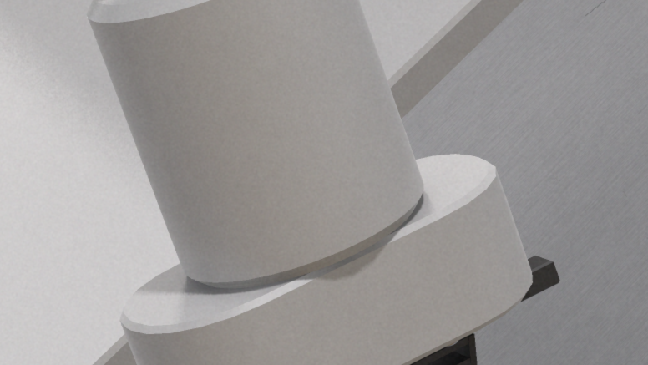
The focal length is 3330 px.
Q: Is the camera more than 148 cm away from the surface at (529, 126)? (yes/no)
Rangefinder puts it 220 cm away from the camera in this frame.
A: yes
